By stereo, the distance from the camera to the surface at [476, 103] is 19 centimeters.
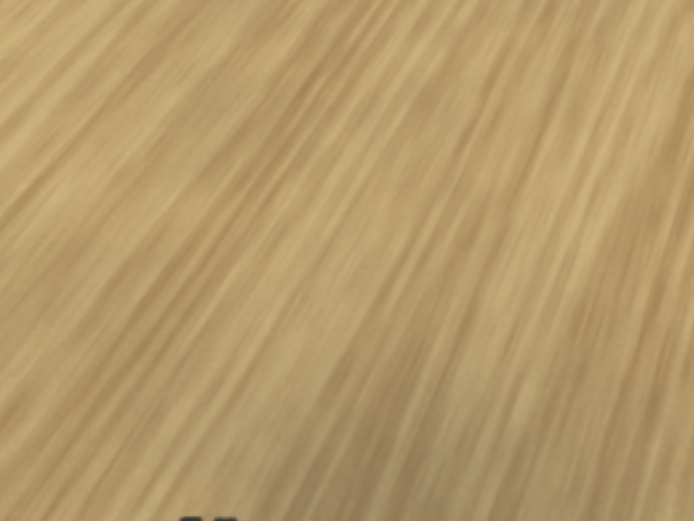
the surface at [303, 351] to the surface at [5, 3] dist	10 centimeters.
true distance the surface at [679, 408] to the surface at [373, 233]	5 centimeters.
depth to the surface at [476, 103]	19 centimeters.
